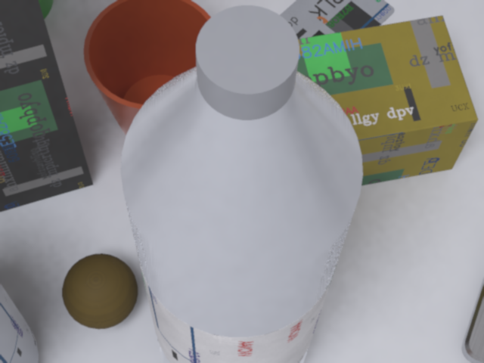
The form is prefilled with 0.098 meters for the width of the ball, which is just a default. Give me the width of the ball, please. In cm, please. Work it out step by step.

Distance from the camera ≈ 53.8 cm
Endpoints: (73, 265), (126, 317)
Size in the image = sqrt((126 - 73)^2 + (317 - 265)^2) = 74 px
Focal length ≈ 960 px
Real size = distance from the camera * size in the image / focal length = 53.8 * 74 / 960 = 4.1 cm
